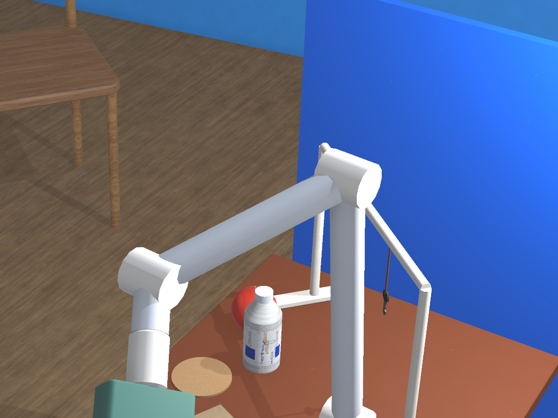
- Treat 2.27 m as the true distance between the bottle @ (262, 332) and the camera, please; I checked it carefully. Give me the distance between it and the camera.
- The camera sees the bottle @ (262, 332) at a depth of 2.27 m.
